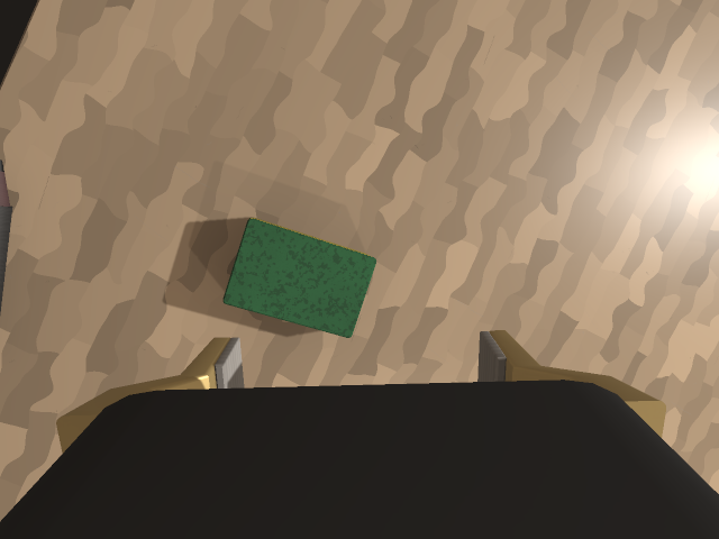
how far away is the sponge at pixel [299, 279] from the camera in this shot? The sponge at pixel [299, 279] sits 13.4 inches from the camera.
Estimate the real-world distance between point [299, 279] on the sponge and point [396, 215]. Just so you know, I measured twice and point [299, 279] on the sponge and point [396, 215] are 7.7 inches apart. Straight-line distance, point [299, 279] on the sponge to point [396, 215]: 7.7 inches.
